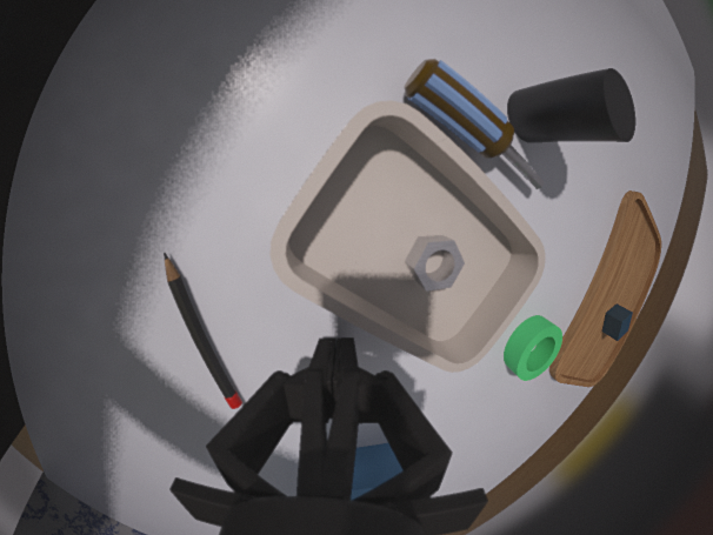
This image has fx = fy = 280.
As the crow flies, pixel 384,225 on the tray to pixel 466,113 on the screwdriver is 0.069 metres.
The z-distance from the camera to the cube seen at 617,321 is 0.197 metres.
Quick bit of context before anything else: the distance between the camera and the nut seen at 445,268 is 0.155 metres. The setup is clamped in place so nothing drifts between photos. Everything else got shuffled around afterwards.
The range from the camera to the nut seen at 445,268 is 0.155 metres.
